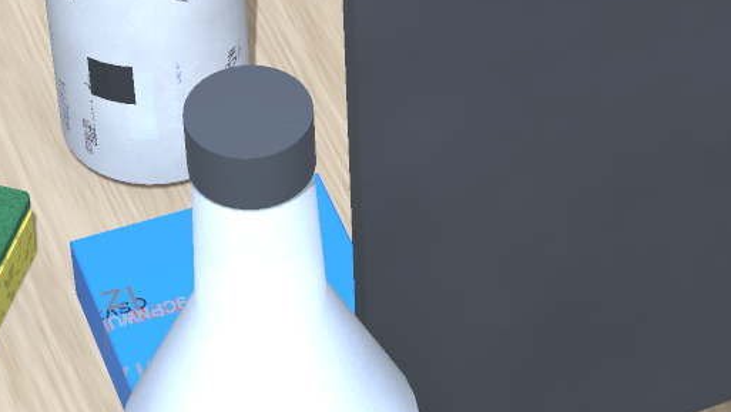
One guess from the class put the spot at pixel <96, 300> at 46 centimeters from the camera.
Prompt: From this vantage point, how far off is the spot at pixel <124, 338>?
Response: 111.6 centimeters

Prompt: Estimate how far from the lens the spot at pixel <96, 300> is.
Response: 112.7 centimeters

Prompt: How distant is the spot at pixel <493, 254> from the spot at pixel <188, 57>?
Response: 26 centimeters

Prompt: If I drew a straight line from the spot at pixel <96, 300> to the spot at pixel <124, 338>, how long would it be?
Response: 1.9 centimeters

